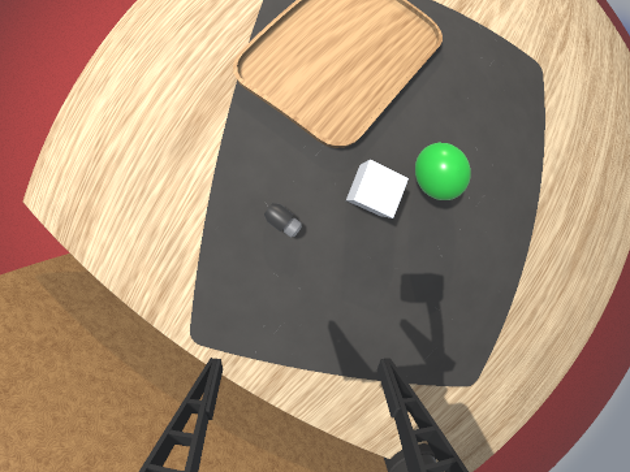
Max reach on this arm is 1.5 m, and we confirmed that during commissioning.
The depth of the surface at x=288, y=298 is 0.3 m.
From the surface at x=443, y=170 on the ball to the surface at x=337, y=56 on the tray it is 0.169 m.
